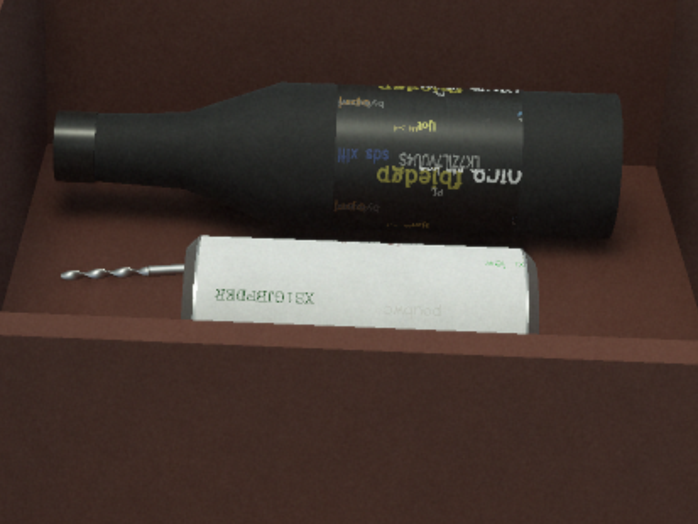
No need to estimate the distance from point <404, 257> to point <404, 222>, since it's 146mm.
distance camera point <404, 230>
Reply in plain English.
924mm.
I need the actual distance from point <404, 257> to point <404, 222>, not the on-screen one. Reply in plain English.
146mm
